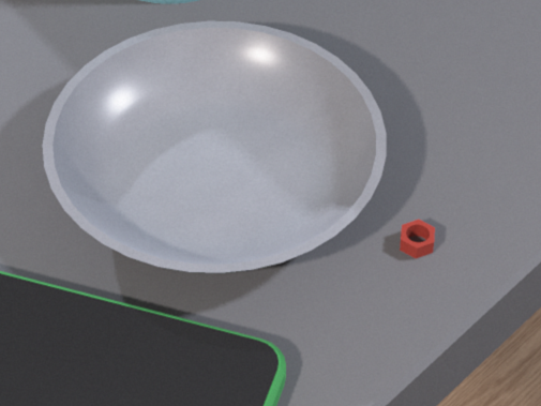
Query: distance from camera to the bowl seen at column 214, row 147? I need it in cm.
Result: 56.1
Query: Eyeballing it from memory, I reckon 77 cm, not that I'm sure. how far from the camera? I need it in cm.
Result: 56.1
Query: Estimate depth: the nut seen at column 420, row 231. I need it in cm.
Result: 54.2
